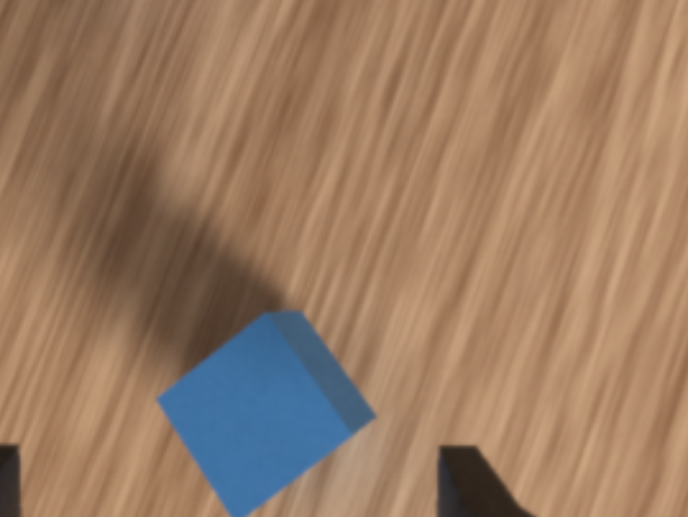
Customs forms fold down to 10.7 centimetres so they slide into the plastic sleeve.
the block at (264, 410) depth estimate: 20.4 centimetres
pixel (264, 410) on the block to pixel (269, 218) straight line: 6.2 centimetres
